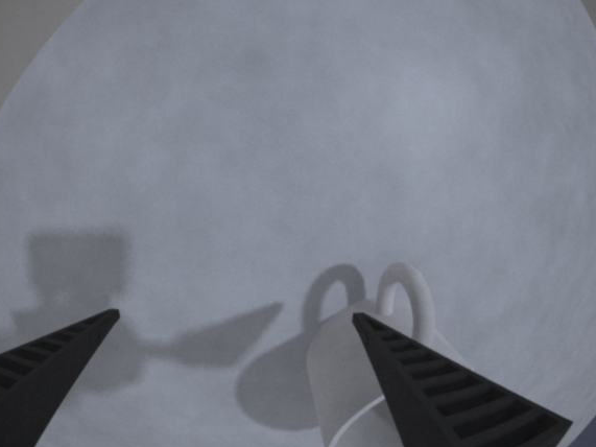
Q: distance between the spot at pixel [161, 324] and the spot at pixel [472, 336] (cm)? 23.6 centimetres
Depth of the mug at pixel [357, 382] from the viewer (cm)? 11.7 centimetres
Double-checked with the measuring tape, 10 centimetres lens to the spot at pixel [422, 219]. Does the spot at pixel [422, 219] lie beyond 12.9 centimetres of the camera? no
